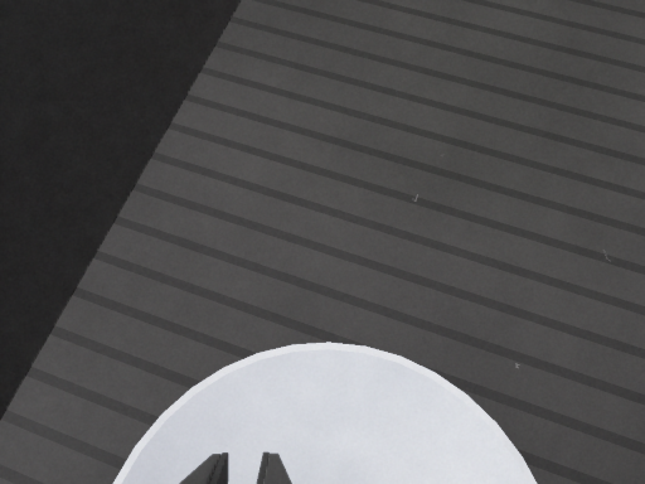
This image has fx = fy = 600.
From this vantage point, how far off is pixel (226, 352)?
30.2 cm.

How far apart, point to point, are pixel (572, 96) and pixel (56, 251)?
75.3 cm.

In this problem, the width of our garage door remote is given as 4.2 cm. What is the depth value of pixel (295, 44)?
38.6 cm.

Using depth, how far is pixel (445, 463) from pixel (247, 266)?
14 cm.

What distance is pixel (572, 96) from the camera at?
36.3 cm.

